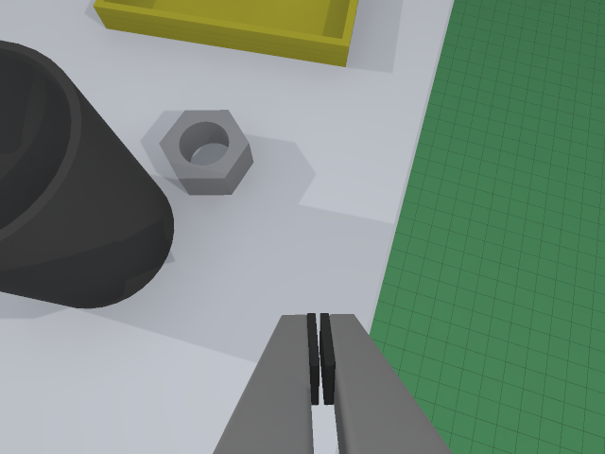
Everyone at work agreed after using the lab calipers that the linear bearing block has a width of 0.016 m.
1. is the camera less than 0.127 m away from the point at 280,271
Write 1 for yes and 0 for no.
0
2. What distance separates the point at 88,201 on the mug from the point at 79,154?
About 0.016 m.
